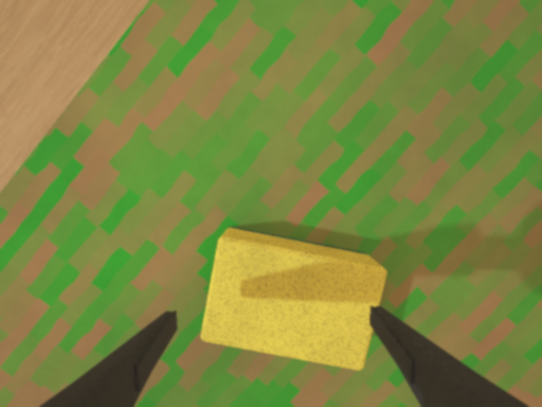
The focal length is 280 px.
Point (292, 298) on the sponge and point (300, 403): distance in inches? 4.4 in
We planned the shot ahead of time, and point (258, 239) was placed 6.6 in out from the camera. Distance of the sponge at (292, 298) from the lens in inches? 6.2 in
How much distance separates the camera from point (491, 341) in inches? 7.8 in
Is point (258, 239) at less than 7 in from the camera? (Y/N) Y
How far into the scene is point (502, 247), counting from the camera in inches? 7.5 in
